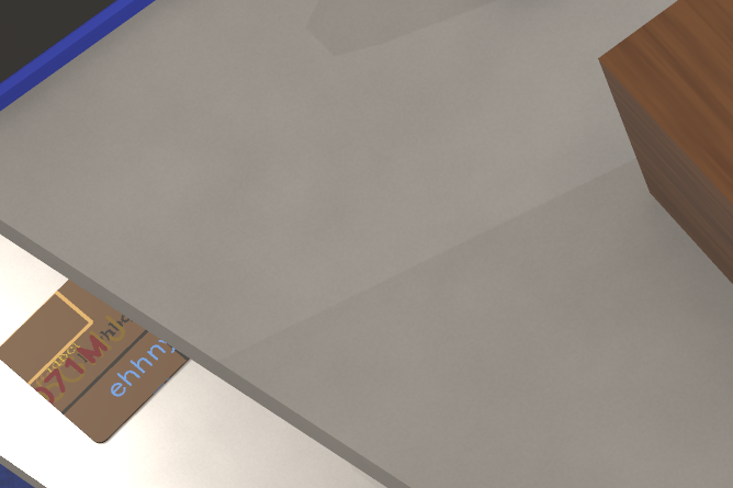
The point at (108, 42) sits 0.97 meters from the camera.
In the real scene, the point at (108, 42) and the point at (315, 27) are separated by 0.05 meters, point to point.
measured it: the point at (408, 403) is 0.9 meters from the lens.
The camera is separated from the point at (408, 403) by 0.9 meters.
